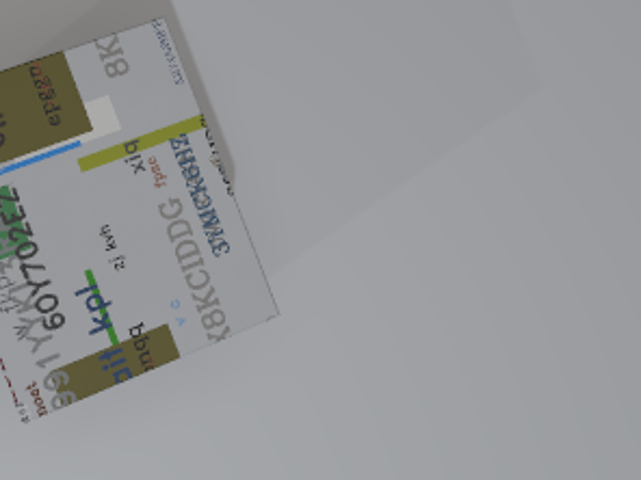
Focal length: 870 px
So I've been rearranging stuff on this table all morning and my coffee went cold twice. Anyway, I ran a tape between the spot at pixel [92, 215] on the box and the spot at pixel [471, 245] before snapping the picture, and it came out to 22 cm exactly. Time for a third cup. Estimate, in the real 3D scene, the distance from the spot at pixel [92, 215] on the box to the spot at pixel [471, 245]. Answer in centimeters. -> It comes to 22 cm.
